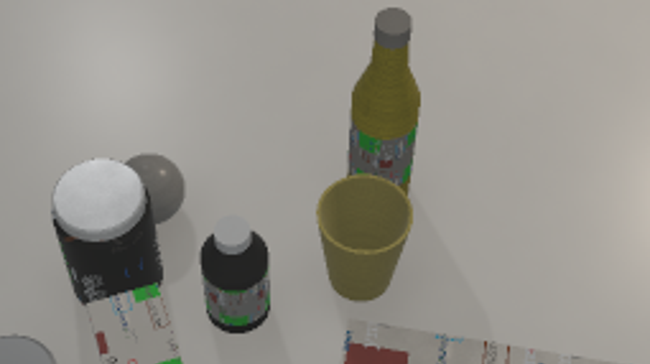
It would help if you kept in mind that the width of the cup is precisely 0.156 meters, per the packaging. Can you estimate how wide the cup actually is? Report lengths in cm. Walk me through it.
Physical size = 15.6 cm, as given
So the width is 15.6 cm.
